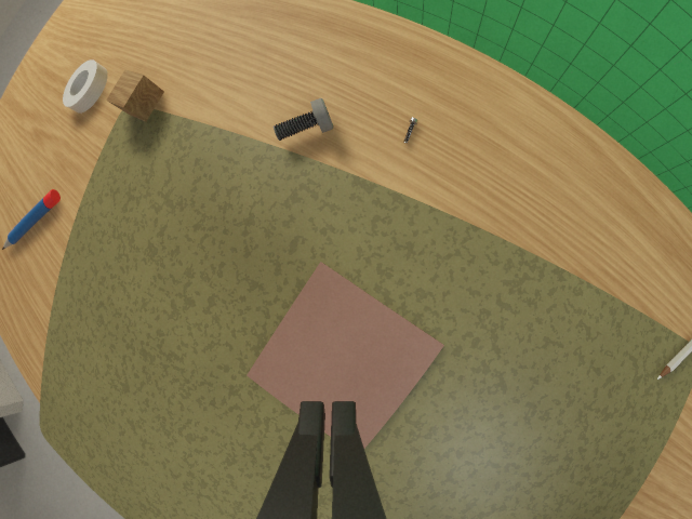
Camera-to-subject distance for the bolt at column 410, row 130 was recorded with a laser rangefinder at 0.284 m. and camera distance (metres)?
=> 0.284 m
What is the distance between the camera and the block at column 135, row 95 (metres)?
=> About 0.3 m
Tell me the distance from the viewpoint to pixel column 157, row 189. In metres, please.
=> About 0.325 m
